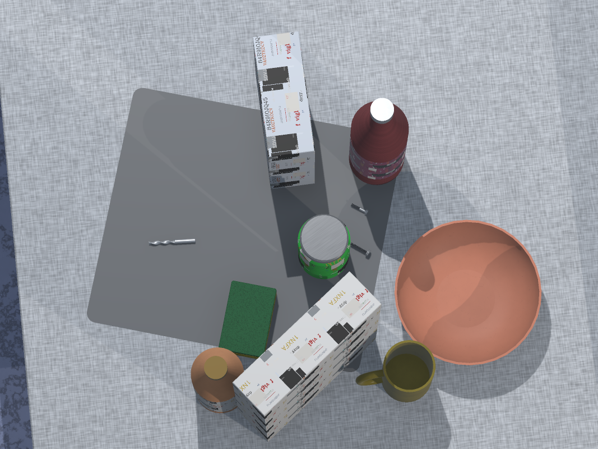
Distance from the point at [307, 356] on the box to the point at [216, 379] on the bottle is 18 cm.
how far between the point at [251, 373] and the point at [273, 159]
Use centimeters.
37
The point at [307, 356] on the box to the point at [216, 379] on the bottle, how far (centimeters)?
18
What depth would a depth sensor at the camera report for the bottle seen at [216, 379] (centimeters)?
407
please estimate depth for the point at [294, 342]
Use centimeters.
396
